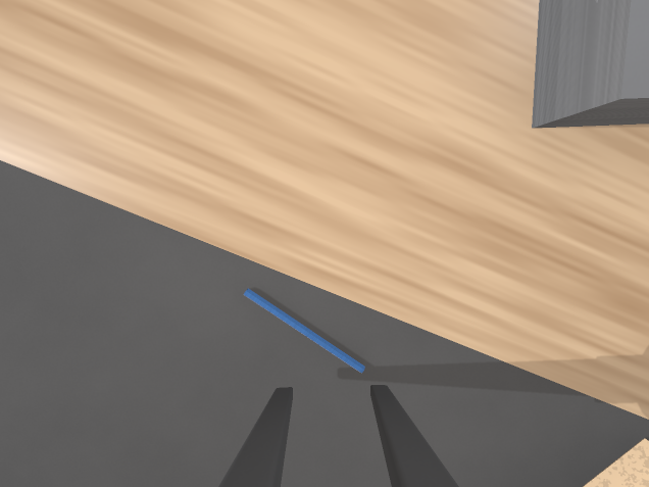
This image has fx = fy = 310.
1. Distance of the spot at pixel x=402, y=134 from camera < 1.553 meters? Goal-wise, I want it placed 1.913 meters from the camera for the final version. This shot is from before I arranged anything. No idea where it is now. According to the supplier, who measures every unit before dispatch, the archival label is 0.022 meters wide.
yes
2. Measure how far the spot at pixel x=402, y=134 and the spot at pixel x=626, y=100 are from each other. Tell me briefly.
The spot at pixel x=402, y=134 and the spot at pixel x=626, y=100 are 0.061 meters apart.
